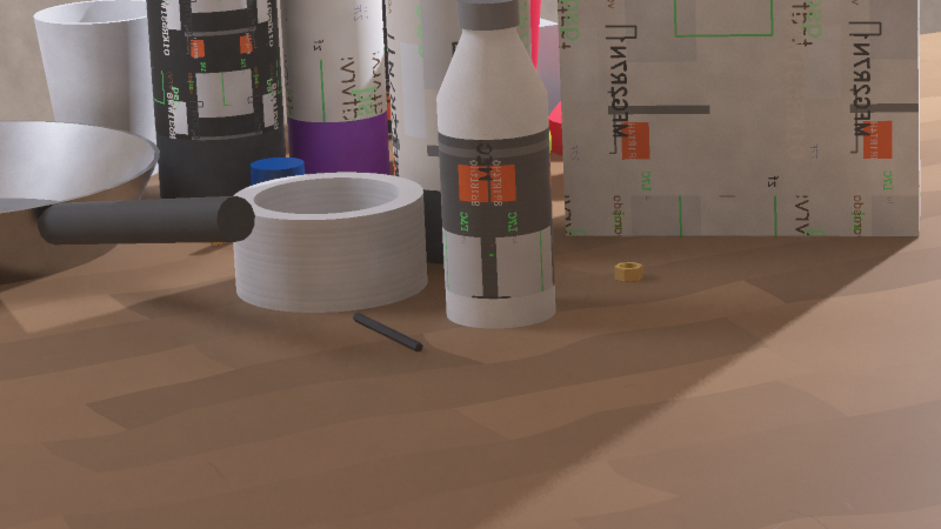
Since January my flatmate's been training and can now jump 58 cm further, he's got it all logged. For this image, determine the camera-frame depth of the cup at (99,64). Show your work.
Real span ≈ 6.4 cm
Opposite edges: (45, 78), (150, 70)
Span in pixels = √((150 - 45)² + (78 - 70)²) = 105 px
Focal length ≈ 2790 px
Distance from the camera = focal length · real span / span in pixels = 2790 · 6.4 / 105 = 170.1 cm
